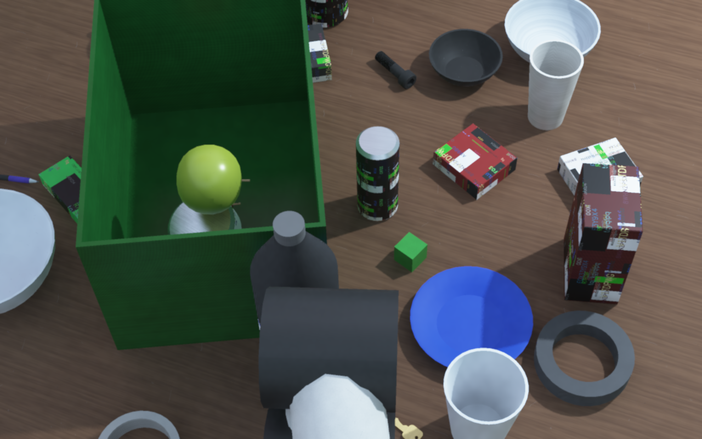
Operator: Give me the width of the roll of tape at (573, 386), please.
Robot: Around 0.11 m.
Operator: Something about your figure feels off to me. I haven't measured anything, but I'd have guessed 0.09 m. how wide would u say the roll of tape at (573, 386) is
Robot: Around 0.11 m.
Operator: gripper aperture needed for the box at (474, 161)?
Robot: Around 0.09 m.
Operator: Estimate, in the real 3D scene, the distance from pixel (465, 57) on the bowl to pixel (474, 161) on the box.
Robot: Around 0.21 m.
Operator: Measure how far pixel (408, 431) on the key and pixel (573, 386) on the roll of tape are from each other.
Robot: Around 0.19 m.
